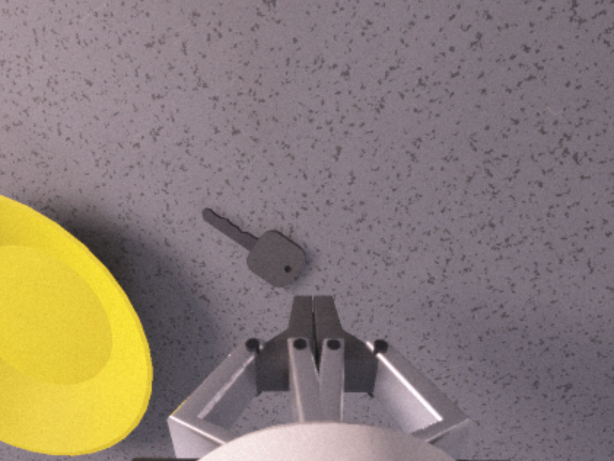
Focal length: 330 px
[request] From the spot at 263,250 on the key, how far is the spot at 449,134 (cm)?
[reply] 10.2 cm
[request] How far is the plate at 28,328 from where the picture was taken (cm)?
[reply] 20.8 cm
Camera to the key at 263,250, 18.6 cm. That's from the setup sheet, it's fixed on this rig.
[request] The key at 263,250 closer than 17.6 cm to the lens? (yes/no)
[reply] No
